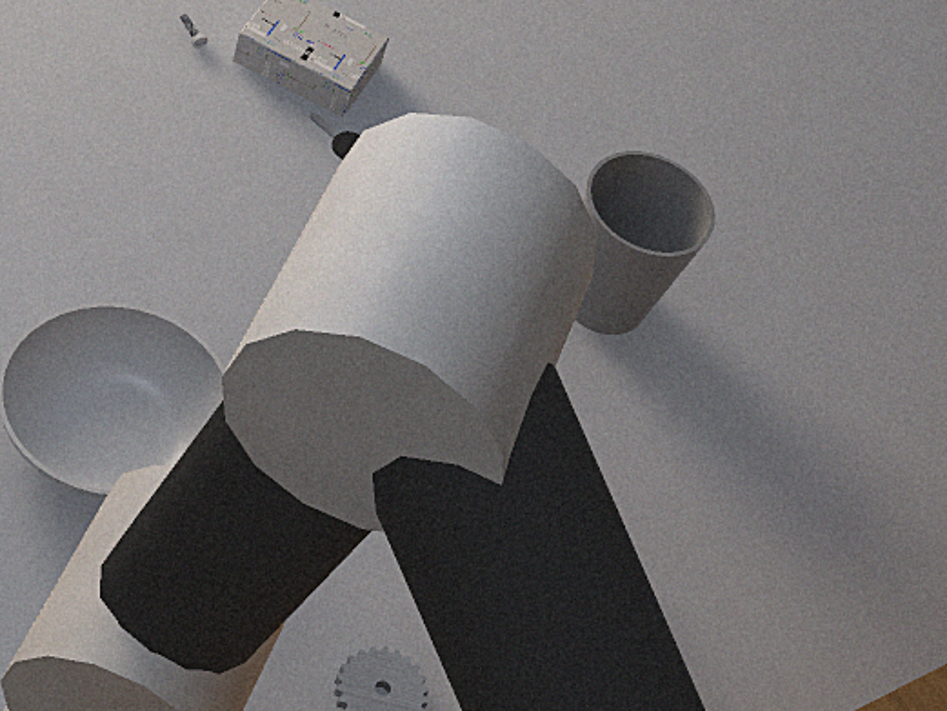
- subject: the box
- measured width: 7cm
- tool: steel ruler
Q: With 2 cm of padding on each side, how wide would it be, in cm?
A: 11
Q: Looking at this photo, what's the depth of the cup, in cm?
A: 104.6
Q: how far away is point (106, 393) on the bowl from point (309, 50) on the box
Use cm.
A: 24.1
